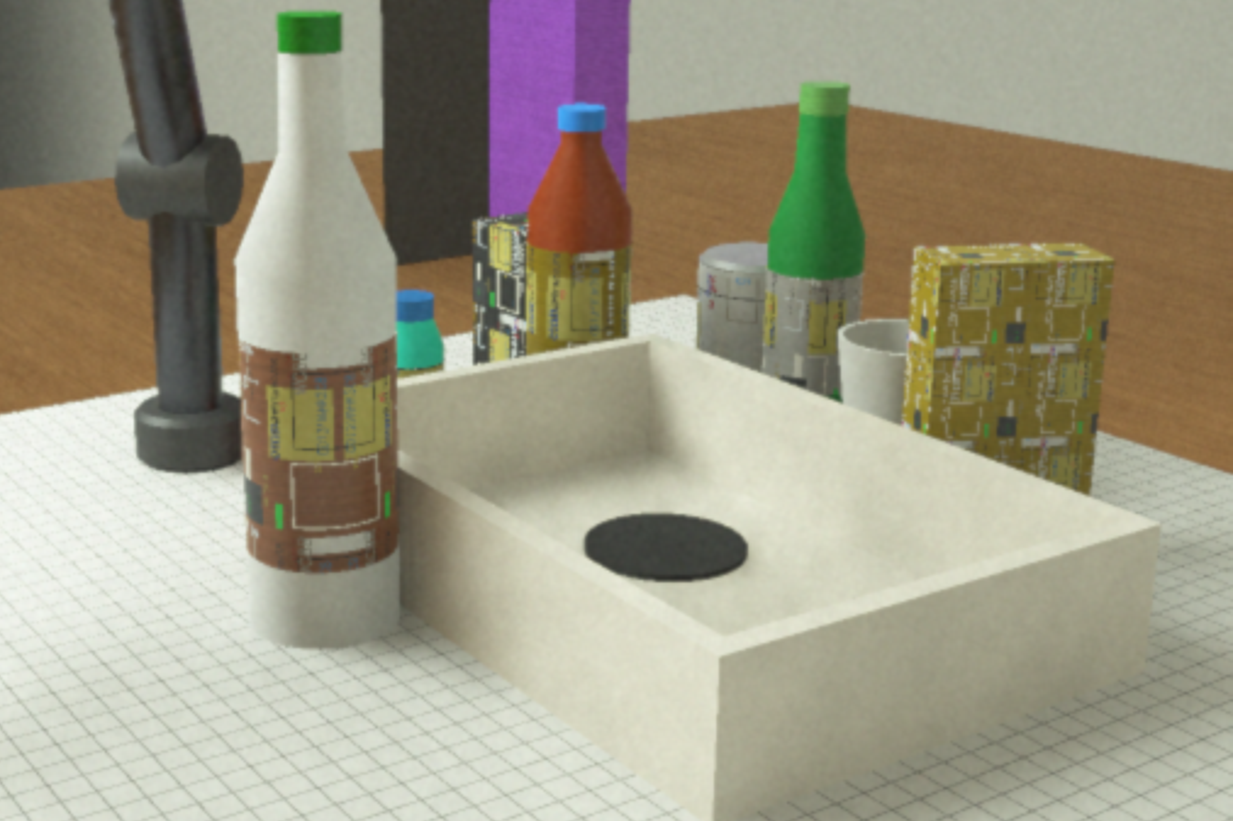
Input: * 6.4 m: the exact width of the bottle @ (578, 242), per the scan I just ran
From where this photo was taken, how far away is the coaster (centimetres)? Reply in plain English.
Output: It's roughly 96.9 centimetres from the lens.
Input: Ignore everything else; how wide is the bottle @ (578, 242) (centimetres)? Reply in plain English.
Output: That 6.4 m doesn't fit this picture. I'd estimate 6.4 centimetres.
